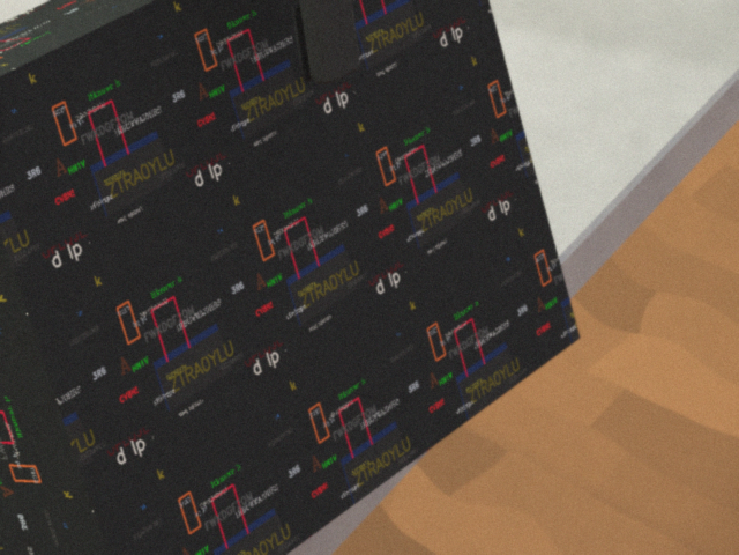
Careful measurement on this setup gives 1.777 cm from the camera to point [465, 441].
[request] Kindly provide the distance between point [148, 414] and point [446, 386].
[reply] Close to 0.129m.
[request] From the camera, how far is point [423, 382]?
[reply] 0.851m, roughly.
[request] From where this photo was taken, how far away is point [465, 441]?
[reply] It looks closer to 1.777m, so I'd double-check that 1.777 cm.
